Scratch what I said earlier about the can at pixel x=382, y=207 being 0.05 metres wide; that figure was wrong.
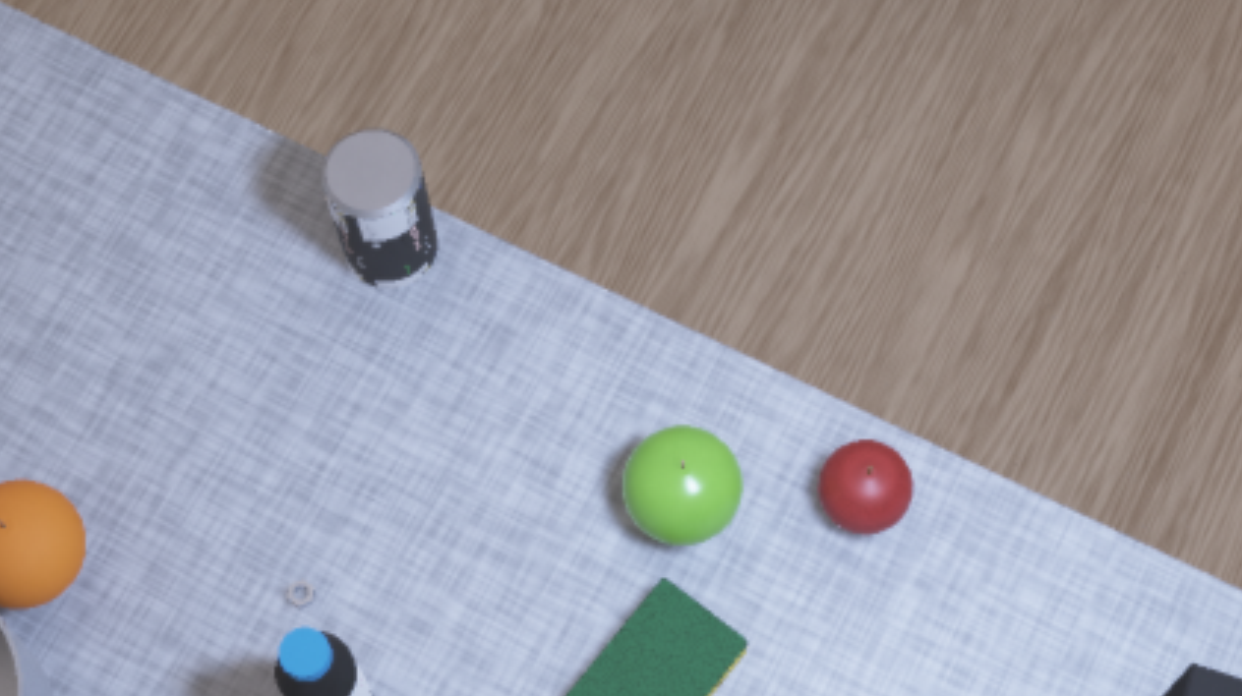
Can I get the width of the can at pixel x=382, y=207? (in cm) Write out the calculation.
Depth ≈ 145.7 cm
Opposite edges: (336, 218), (425, 198)
Apparent size = sqrt((425 - 336)^2 + (218 - 198)^2) = 91 px
Focal length ≈ 2230 px
Real size = depth * apparent size / focal length = 145.7 * 91 / 2230 = 5.9 cm
